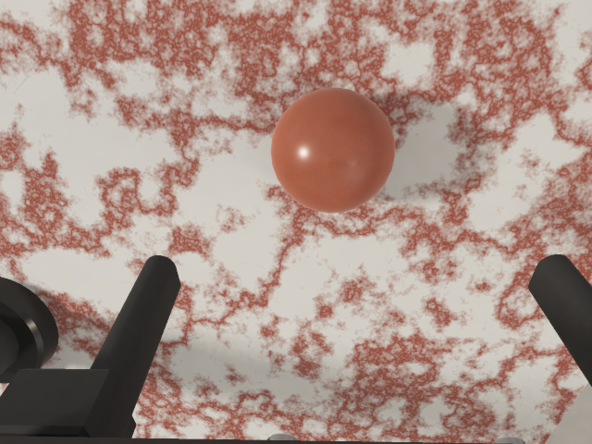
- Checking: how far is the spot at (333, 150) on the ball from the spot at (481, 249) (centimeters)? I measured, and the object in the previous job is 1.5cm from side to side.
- 14cm.
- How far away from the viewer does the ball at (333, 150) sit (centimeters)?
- 18cm.
